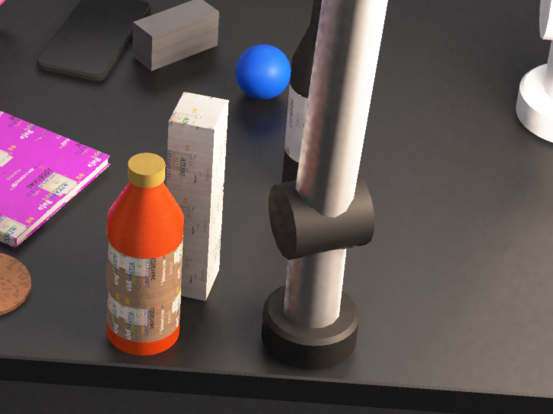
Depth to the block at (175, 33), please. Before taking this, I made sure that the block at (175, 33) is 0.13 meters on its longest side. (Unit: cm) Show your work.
Real size ~ 13.0 cm (given)
Edges: (132, 49), (218, 18)
Apparent size = sqrt((218 - 132)**2 + (49 - 18)**2) = 91 px
Focal length ~ 1750 px
Depth = focal length * real size / apparent size = 1750 * 13.0 / 91 = 250.0 cm
